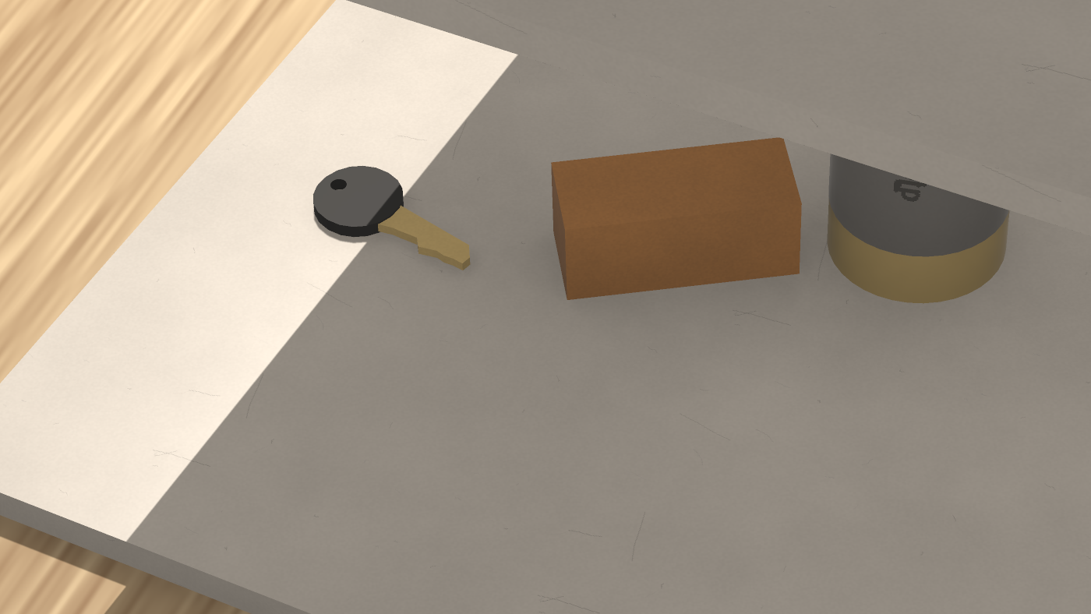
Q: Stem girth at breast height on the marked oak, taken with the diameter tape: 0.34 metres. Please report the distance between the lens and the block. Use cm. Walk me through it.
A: Physical size ≈ 5.8 cm
Opposite edges: (553, 231), (801, 204)
Size in the image = √((801 - 553)² + (231 - 204)²) = 249 px
Focal length ≈ 3450 px
Distance from the camera = focal length × physical size / size in the image = 3450 × 5.8 / 249 = 80.4 cm
